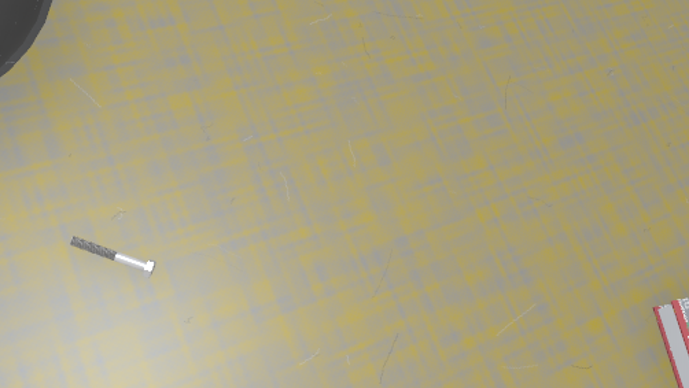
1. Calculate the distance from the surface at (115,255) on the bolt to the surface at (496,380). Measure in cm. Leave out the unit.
16.8
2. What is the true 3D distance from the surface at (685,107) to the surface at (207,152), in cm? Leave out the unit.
27.4
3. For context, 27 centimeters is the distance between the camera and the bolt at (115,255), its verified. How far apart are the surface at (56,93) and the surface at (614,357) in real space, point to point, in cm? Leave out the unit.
27.4
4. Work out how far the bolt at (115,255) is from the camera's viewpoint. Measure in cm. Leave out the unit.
27
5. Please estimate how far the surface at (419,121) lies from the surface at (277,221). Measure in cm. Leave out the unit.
9
